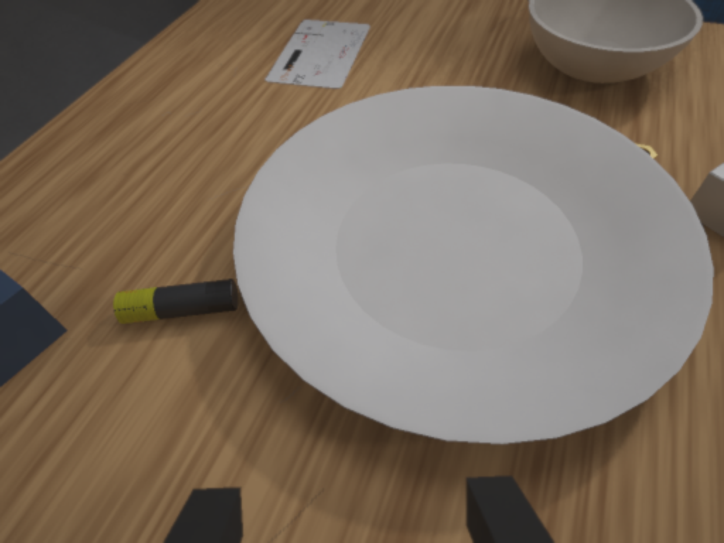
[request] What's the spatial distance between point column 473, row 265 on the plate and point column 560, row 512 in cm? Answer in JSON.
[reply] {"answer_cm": 10.4}
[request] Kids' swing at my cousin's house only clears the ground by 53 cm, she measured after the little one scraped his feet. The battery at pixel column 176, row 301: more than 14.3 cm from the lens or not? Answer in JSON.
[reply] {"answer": true}
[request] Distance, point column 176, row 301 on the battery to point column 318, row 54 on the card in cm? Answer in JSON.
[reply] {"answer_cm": 22.3}
